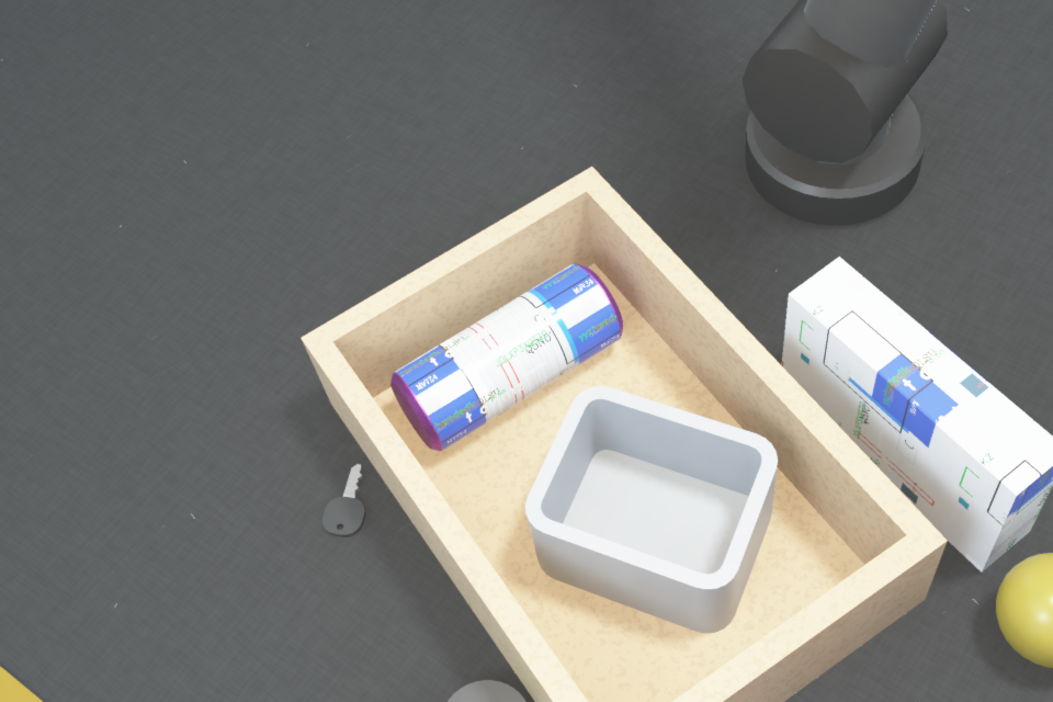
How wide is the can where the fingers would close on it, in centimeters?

5.1cm

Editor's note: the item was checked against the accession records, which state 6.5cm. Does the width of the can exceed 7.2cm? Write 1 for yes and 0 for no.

0

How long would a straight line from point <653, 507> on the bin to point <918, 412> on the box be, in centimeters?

20.2cm

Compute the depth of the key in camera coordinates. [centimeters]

97.3cm

